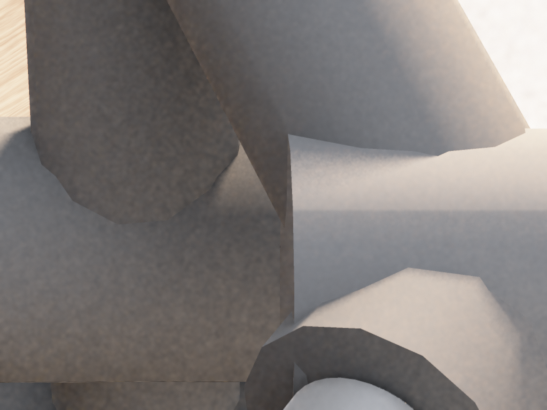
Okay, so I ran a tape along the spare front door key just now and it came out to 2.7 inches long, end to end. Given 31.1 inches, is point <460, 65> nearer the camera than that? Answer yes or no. yes
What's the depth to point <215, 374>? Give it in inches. It's about 26.7 inches away.
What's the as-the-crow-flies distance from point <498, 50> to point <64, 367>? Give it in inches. My estimate is 9.8 inches.
